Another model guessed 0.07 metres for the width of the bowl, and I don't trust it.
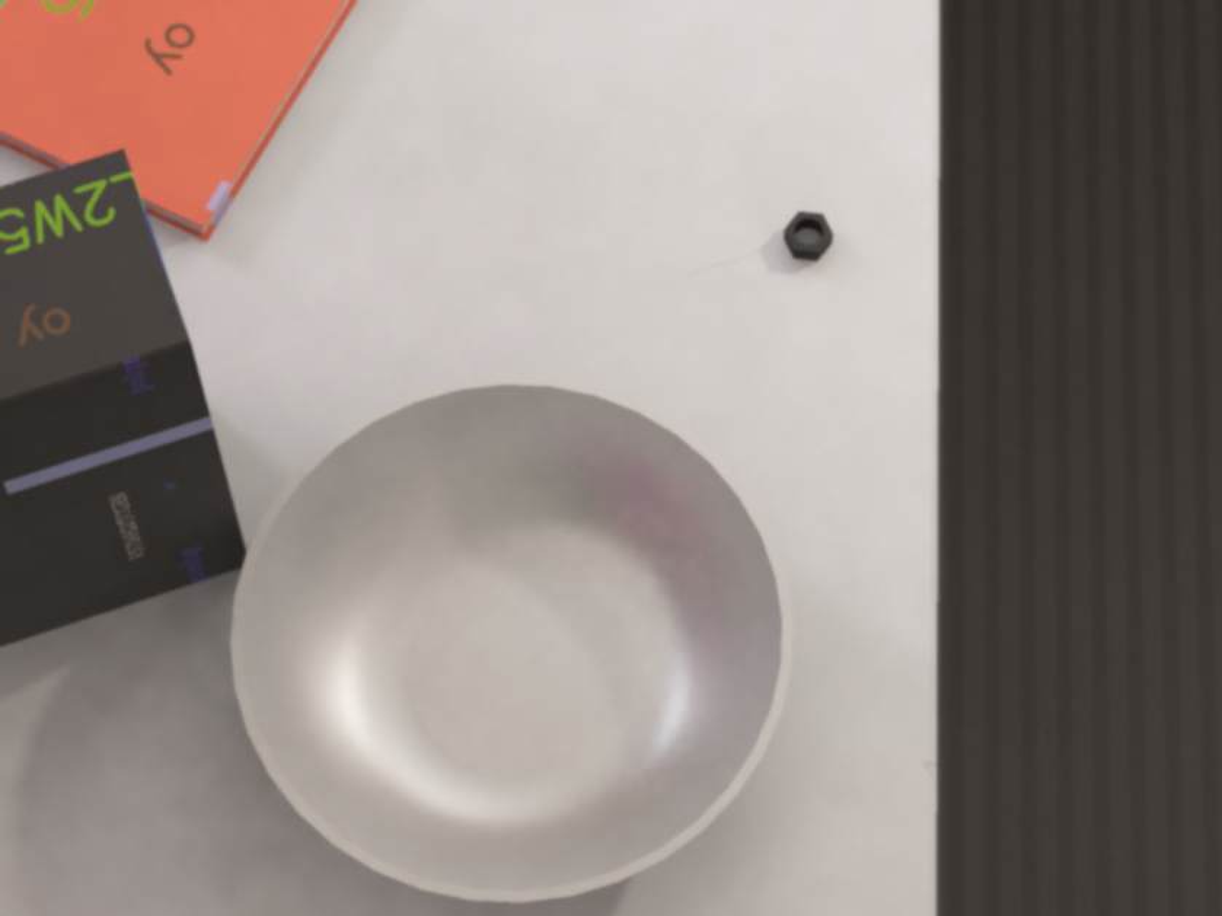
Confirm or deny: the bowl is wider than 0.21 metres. No.
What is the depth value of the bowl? Around 1.02 metres.
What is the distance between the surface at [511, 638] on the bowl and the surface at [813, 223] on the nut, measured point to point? Around 0.16 metres.
